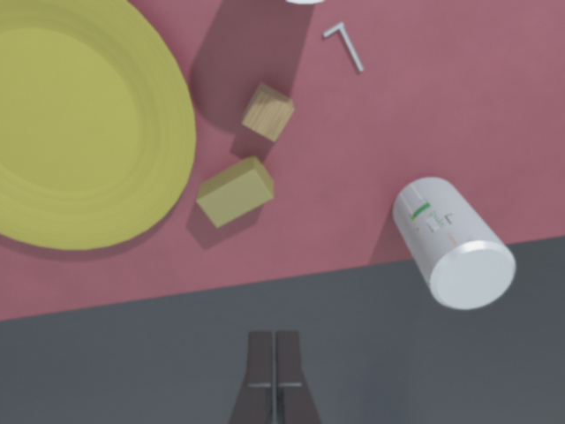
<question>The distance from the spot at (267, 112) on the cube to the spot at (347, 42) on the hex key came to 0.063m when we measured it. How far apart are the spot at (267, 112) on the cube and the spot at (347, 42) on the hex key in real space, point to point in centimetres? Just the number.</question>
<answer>6.3</answer>
